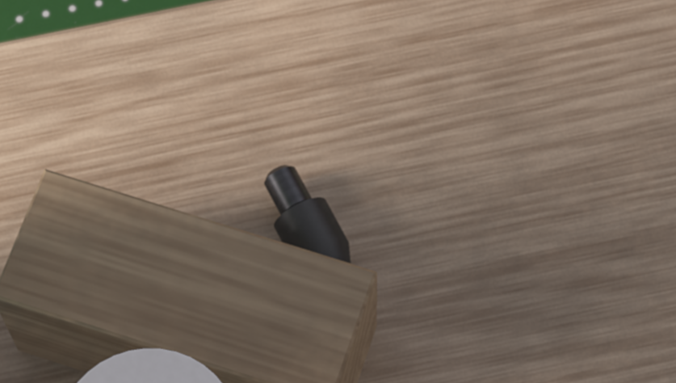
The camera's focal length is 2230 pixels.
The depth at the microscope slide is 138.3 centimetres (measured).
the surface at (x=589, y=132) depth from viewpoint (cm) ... 63.3
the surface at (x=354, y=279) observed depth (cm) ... 56.8
